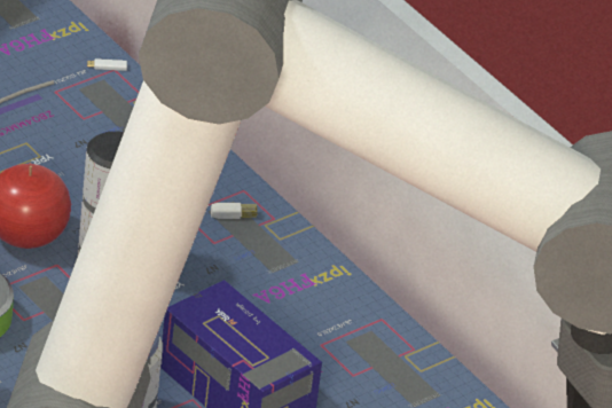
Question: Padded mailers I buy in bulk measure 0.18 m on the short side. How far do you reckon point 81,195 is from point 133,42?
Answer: 0.37 m

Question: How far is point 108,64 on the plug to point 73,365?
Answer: 0.69 m

